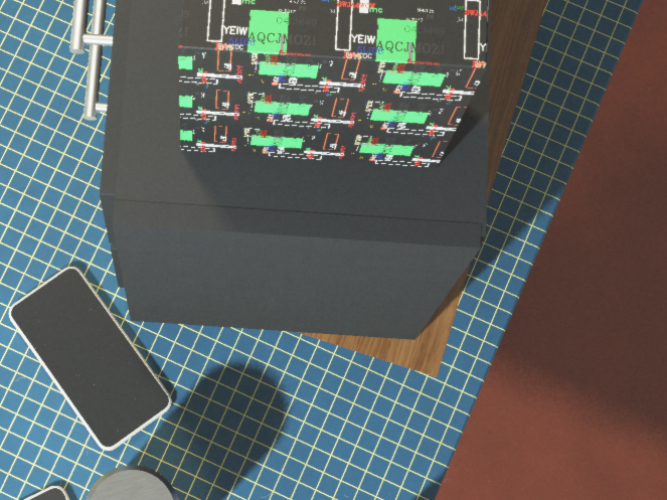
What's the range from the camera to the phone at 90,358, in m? 1.422m
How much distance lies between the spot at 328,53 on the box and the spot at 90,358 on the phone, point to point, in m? 0.56m
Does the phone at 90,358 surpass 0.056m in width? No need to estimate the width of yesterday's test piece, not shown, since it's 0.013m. yes
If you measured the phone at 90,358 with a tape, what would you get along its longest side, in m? 0.147m
